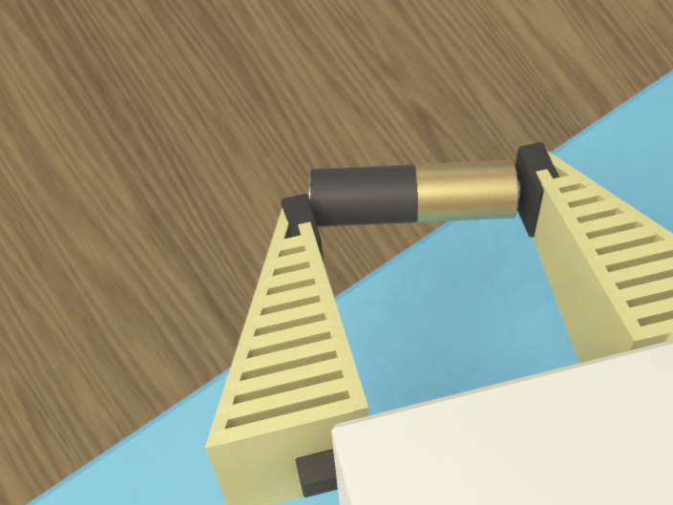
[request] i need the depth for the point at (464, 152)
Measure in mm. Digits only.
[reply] 1247
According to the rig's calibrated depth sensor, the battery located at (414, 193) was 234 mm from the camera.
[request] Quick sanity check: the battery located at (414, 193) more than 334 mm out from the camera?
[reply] No
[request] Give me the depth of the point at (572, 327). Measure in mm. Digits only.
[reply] 230
